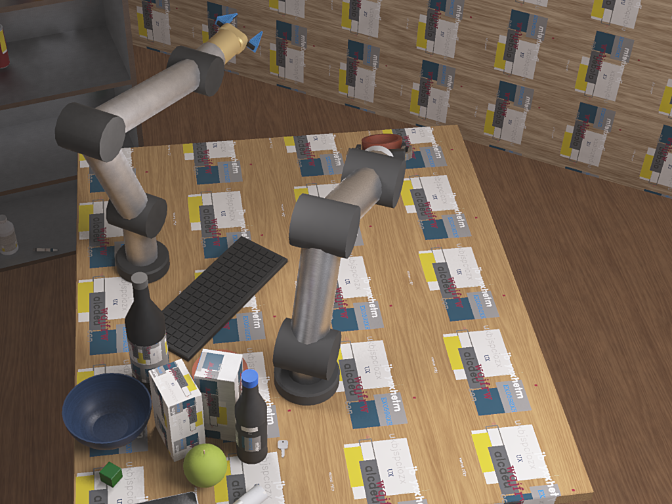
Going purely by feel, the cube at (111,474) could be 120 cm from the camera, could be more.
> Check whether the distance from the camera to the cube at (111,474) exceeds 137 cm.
yes
